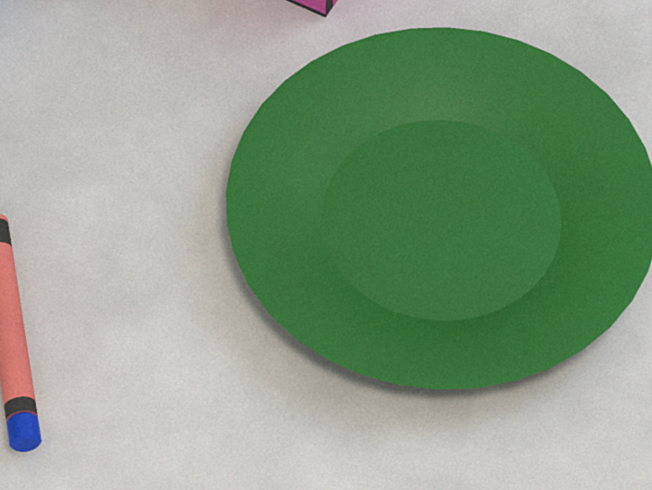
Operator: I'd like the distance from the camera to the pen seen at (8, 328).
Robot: 870 mm, roughly.
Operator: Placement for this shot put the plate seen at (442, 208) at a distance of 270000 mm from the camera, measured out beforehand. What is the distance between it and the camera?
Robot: About 903 mm, going by the photo. Is 270000 mm a typo?
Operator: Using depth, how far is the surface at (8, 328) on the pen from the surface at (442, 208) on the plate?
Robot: Somewhere around 150 mm.
